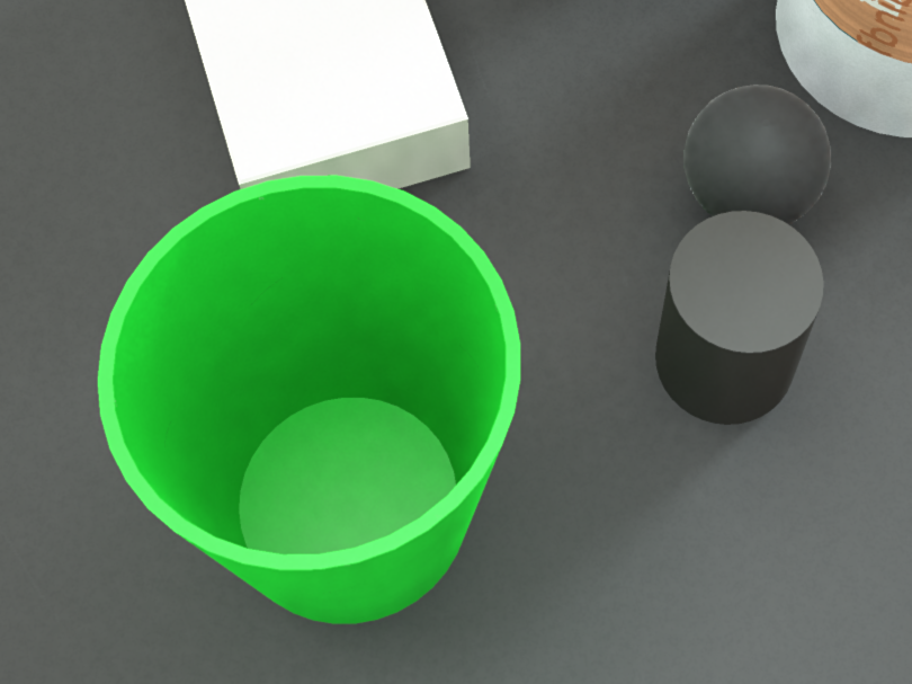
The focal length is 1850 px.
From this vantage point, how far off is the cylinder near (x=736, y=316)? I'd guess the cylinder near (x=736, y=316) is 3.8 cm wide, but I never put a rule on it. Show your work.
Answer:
Actual span ~ 3.6 cm
Endpoints: (665, 294), (806, 341)
Span in the image = sqrt((806 - 665)**2 + (341 - 294)**2) = 149 px
Depth = focal length * actual span / span in the image = 1850 * 3.6 / 149 = 44.7 cm
